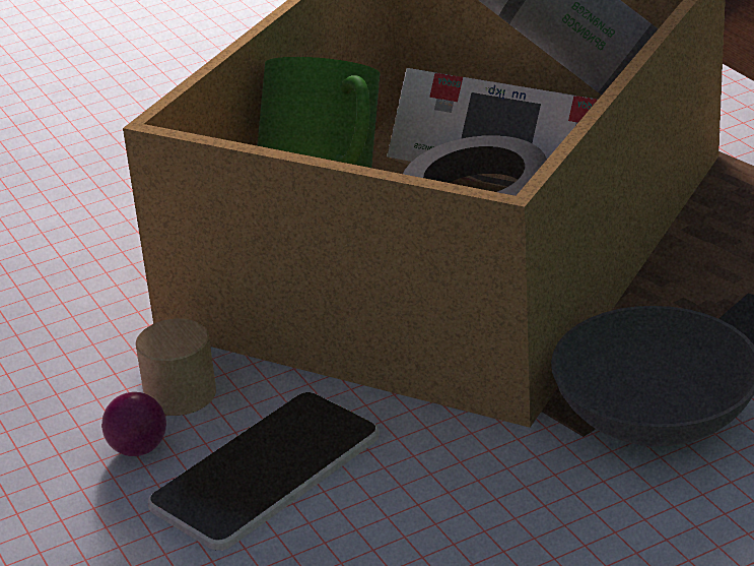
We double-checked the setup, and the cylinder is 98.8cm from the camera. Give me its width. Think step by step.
Depth = 98.8 cm (given)
Opposite edges: (140, 373), (211, 361)
Span in pixels = sqrt((211 - 140)**2 + (373 - 361)**2) = 72 px
Focal length ~ 1760 px
True span = depth * span in pixels / focal length = 98.8 * 72 / 1760 = 4.0 cm
